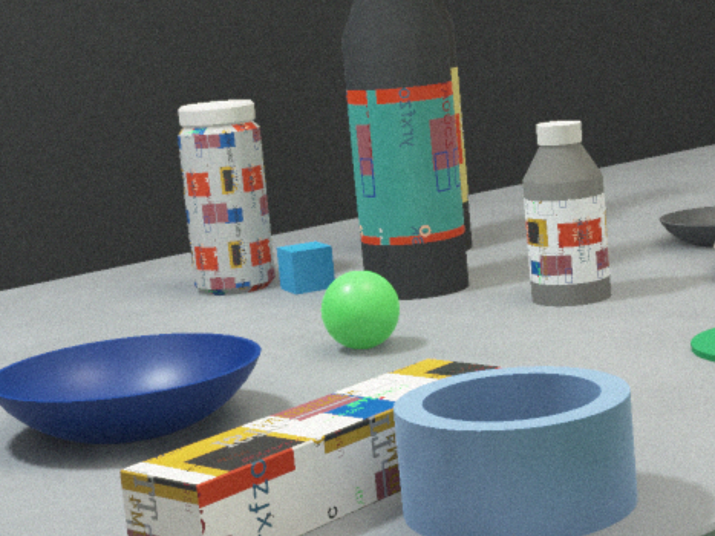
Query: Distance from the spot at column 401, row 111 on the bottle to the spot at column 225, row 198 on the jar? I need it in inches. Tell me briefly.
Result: roughly 6.6 inches
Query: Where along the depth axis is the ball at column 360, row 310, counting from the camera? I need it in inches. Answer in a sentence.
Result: The depth is 38.9 inches.
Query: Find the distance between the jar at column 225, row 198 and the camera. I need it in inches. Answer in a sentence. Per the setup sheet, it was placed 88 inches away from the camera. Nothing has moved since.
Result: It's 88 inches away.
